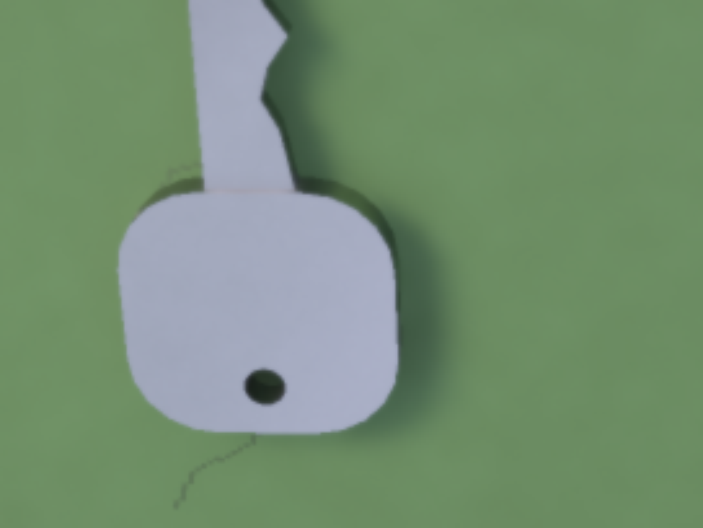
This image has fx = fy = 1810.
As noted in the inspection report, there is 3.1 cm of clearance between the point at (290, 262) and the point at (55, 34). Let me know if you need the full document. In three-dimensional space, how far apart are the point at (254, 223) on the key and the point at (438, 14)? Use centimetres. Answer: 2.7 cm
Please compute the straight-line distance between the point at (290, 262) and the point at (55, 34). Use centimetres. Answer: 3.1 cm
